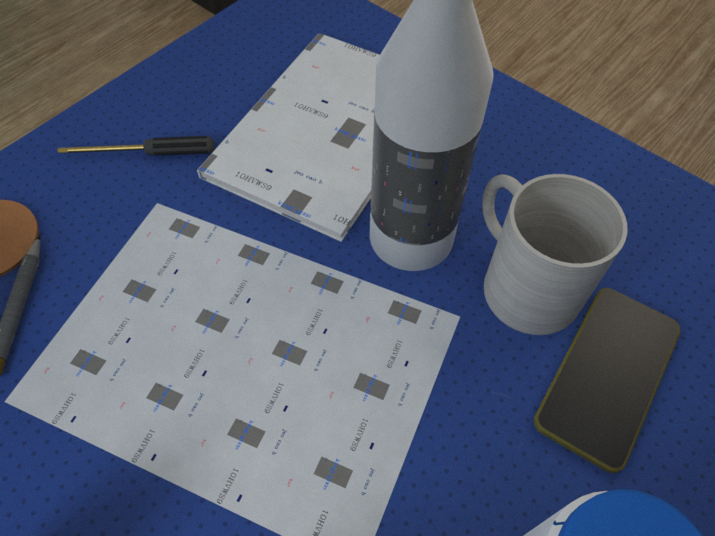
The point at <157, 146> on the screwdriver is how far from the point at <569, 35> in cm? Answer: They're about 166.1 cm apart.
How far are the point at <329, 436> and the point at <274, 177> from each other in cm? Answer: Close to 24.8 cm.
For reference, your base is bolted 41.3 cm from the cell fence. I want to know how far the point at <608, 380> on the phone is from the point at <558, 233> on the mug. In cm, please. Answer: About 12.4 cm, straight-line.
